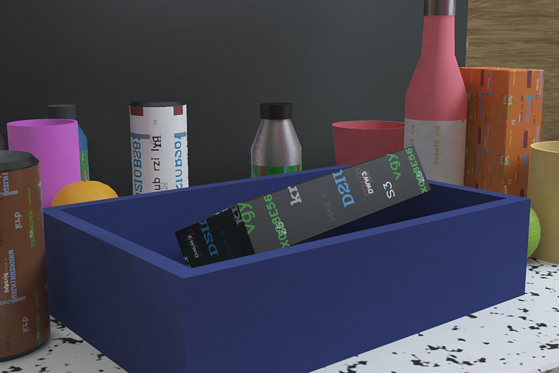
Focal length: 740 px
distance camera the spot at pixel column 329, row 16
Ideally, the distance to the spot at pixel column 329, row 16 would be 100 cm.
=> About 111 cm
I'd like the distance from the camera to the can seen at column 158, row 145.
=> About 85.1 cm
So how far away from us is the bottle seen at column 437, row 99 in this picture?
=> About 70.5 cm
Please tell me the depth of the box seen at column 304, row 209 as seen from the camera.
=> About 49.7 cm
